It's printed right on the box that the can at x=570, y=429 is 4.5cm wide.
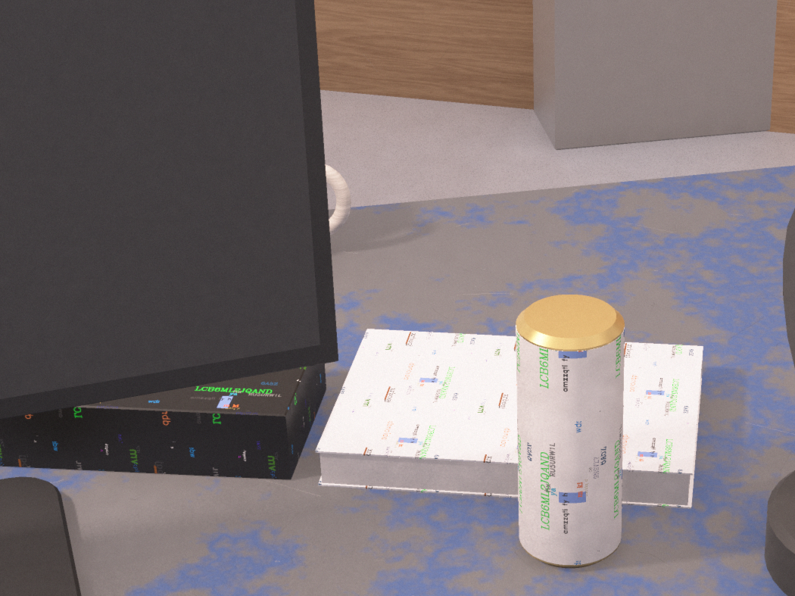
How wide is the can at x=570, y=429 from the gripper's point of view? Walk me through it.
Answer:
Physical span = 4.5 cm (as stated)
No estimate is needed, so the answer is 4.5 cm.
